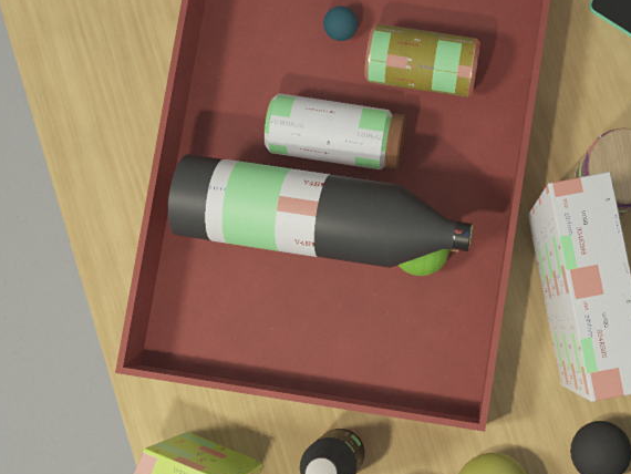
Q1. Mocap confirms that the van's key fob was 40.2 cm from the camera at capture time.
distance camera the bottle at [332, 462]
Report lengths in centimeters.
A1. 112.6 cm.

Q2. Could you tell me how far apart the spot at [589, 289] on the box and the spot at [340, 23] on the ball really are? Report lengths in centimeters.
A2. 46.7 cm.

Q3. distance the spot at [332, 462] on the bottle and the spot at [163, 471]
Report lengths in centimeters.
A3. 16.4 cm.

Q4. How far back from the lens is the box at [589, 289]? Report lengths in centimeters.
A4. 99.4 cm.

